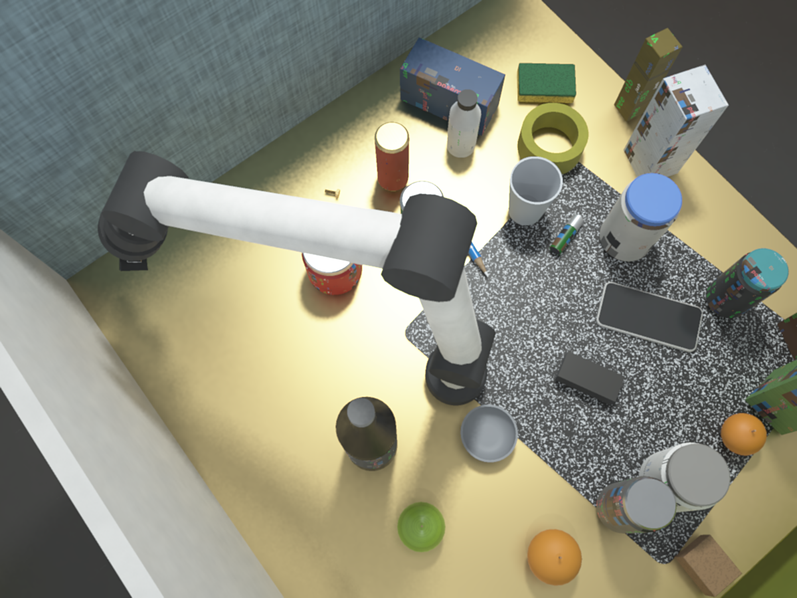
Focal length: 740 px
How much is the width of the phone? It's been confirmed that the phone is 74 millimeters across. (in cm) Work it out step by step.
Real size: about 7.4 cm (your figure)
So the width is 7.4 cm.
